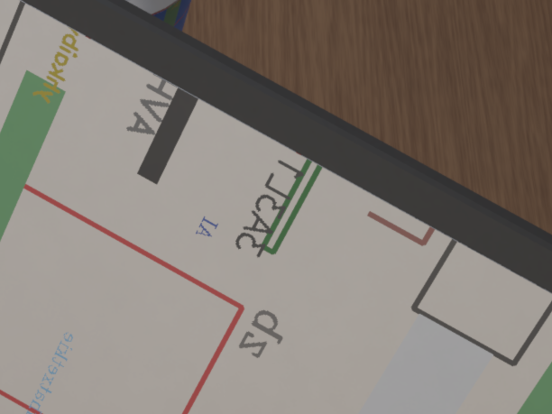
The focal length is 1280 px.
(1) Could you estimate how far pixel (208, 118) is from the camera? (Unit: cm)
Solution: 27.2
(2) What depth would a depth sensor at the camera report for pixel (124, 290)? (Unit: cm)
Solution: 28.9
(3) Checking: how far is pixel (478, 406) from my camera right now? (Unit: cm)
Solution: 27.9
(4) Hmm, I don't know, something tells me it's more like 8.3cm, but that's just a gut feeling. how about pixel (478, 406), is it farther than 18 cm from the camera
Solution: yes
